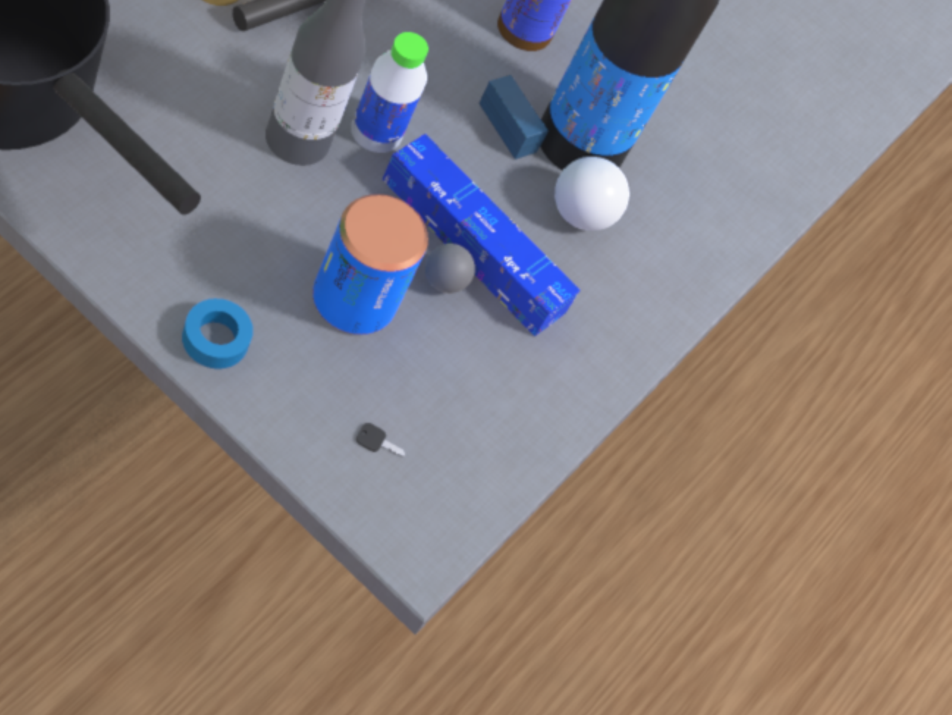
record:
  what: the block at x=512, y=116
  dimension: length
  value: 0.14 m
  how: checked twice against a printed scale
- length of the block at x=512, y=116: 0.14 m.
